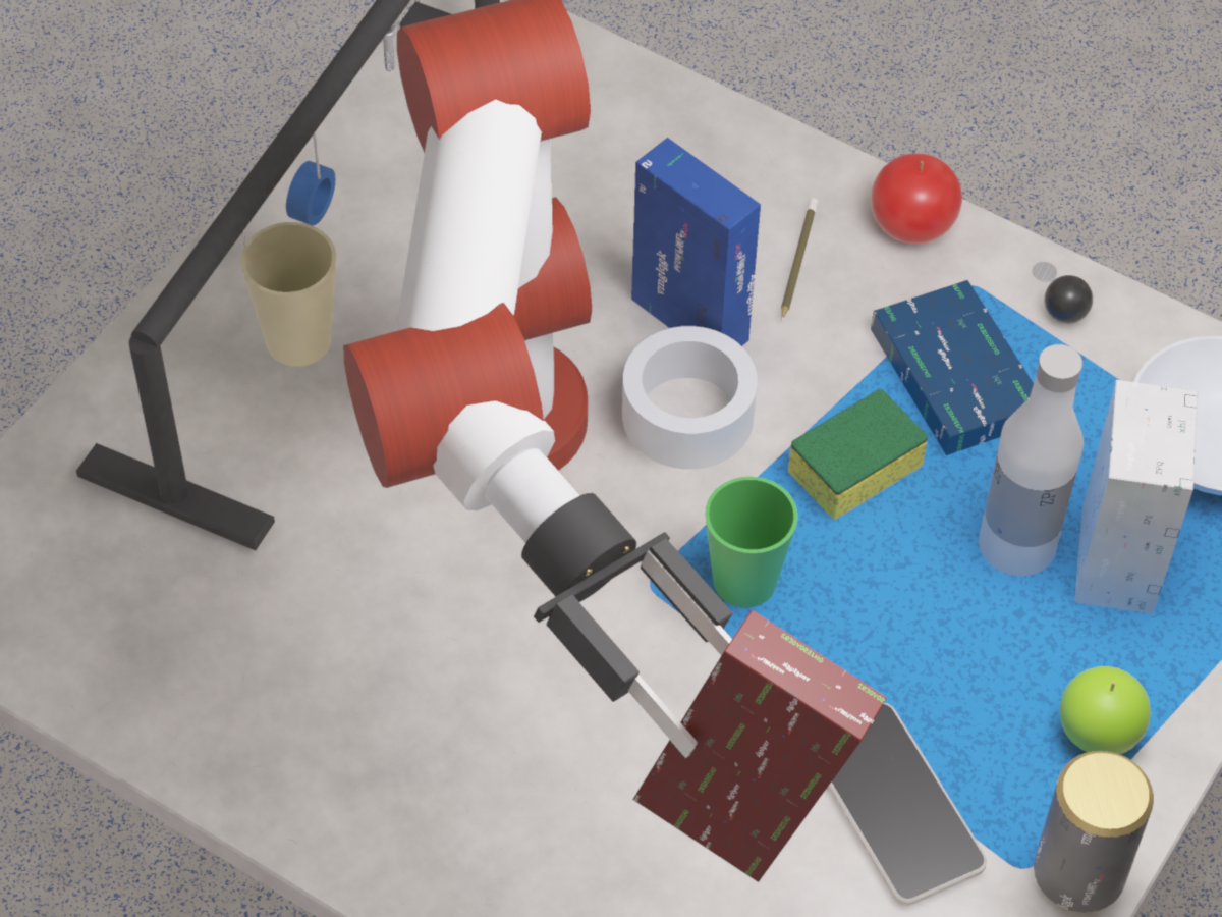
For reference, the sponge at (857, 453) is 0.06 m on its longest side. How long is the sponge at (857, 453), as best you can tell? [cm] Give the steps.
Real size ≈ 6.0 cm, as given
No estimate is needed, so the answer is 6.0 cm.
